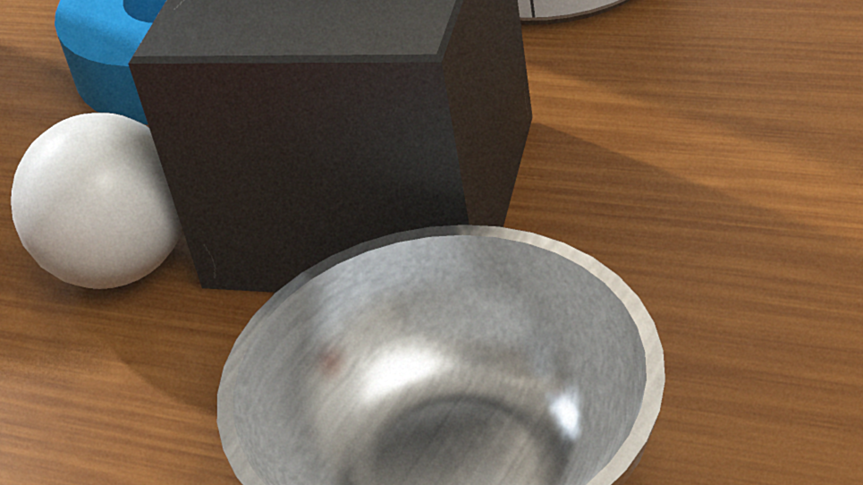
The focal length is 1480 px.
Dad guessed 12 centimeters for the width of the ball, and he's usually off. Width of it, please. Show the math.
Depth ≈ 32.4 cm
Edge pixels: (16, 227), (164, 179)
Size in pixels = √((164 − 16)² + (227 − 179)²) = 156 px
Actual size = depth × size in pixels / focal length = 32.4 × 156 / 1480 = 3.4 cm
